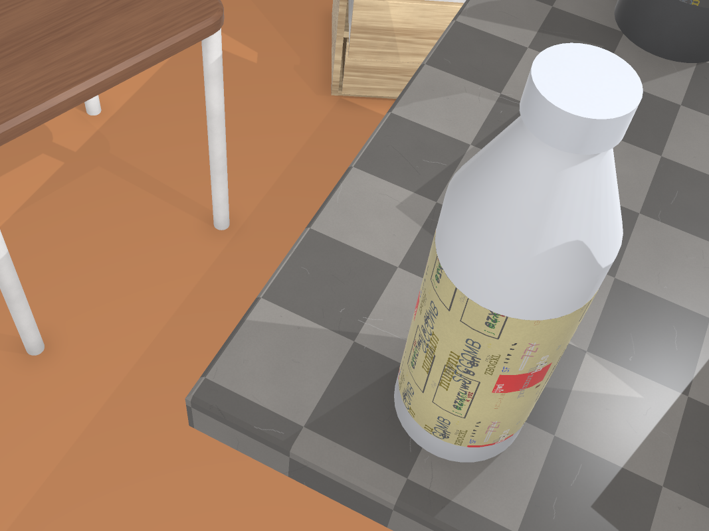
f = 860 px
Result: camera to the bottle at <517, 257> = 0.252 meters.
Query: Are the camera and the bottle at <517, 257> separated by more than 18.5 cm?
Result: Yes
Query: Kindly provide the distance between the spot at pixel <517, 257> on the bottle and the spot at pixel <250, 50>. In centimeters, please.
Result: The segment joining the spot at pixel <517, 257> on the bottle and the spot at pixel <250, 50> has a length of 165.2 cm.
